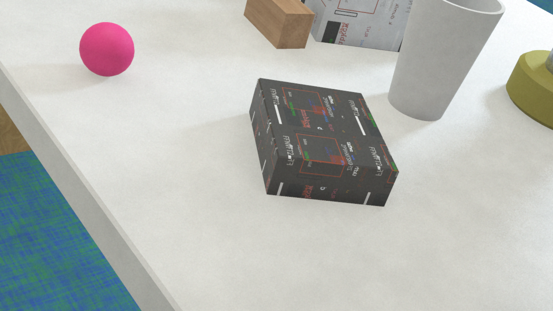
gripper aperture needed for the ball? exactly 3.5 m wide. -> That 3.5 m doesn't fit this picture. I'd estimate 3.5 cm.
